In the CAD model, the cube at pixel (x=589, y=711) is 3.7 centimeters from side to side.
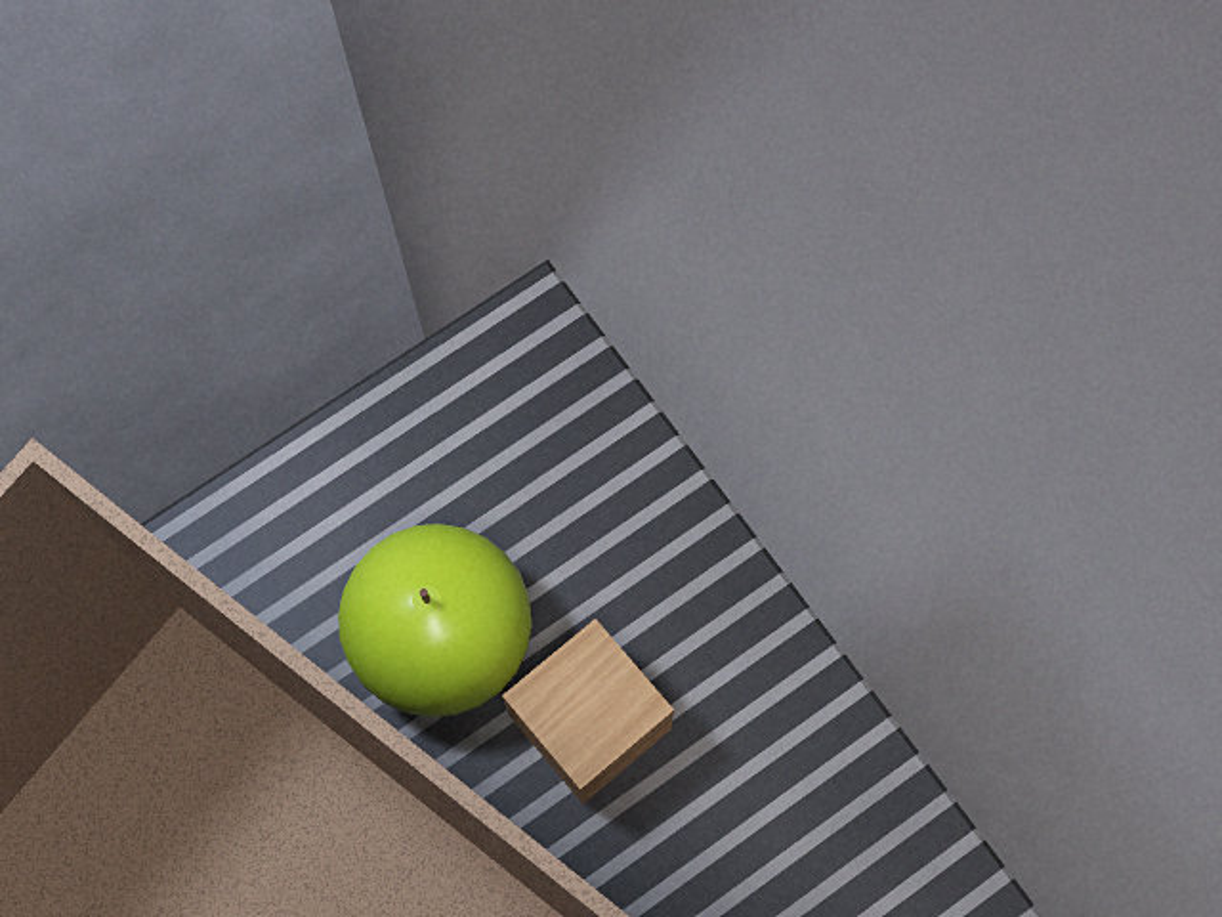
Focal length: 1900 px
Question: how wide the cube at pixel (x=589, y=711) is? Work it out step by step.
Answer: Real size ≈ 3.7 cm (given)
So the width is 3.7 cm.
